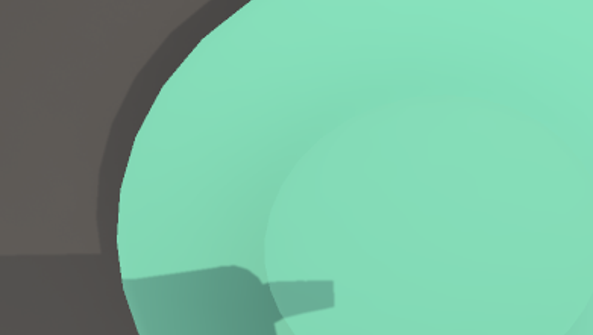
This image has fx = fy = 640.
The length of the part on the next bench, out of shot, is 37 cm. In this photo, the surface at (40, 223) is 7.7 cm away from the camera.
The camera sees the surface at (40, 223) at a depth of 7.7 cm.
